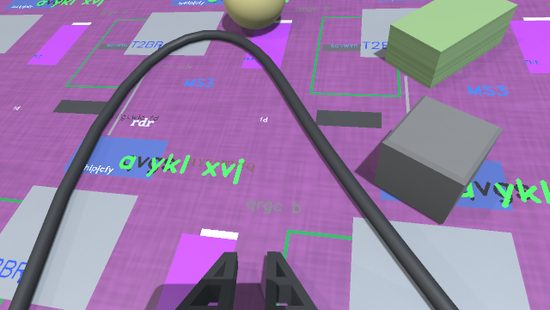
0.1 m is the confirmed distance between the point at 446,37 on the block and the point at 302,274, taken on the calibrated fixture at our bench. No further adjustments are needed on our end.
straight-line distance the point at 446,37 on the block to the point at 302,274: 0.1 m
